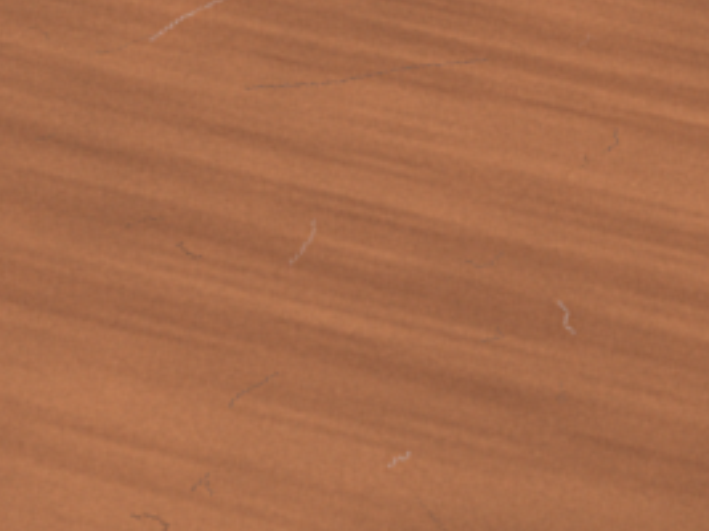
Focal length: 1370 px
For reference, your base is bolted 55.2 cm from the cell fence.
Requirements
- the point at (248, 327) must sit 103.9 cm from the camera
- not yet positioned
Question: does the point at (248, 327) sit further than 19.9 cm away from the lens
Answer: no

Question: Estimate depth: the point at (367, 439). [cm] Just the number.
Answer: 14

